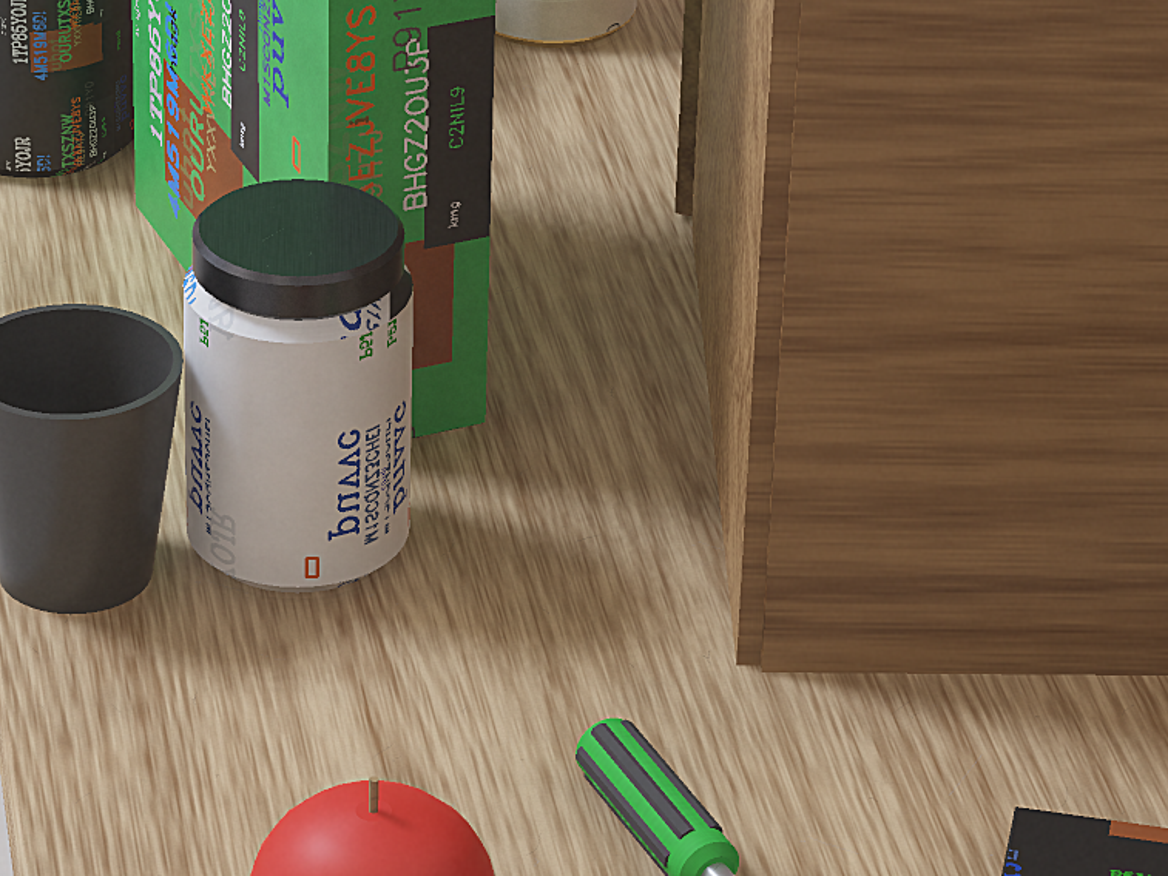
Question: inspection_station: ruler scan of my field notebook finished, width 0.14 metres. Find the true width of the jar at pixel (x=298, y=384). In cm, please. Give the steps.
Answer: Depth: about 140.9 cm
Endpoints: (185, 385), (411, 385)
Size in pixels = 411 - 185 = 226 px
Focal length: about 4690 px
Physical size = depth * size in pixels / focal length = 140.9 * 226 / 4690 = 6.8 cm
